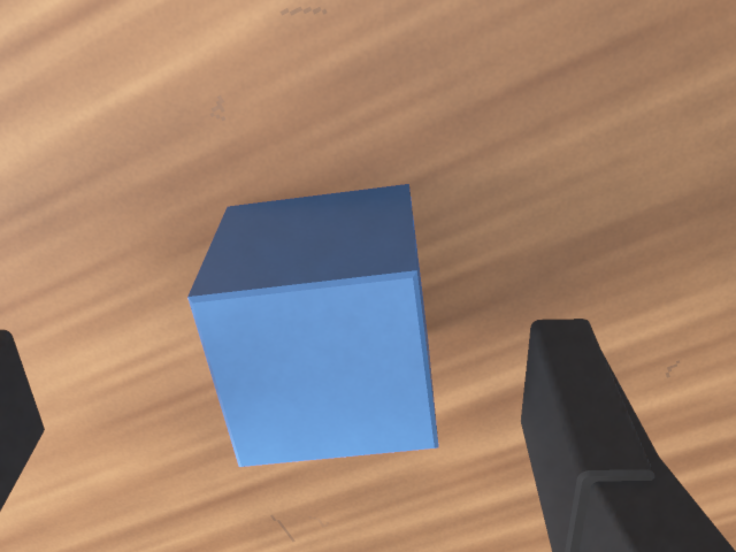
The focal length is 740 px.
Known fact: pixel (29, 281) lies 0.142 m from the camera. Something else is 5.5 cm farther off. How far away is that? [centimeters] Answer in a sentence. That would be 19.7 cm.
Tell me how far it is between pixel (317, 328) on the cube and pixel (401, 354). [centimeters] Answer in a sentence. It comes to 1.3 cm.
